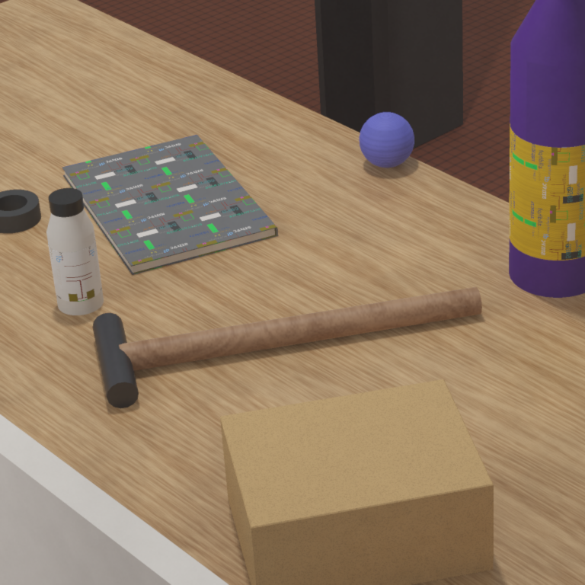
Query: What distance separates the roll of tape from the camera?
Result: 1.77 metres
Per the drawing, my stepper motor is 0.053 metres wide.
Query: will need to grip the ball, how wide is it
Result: 0.06 metres
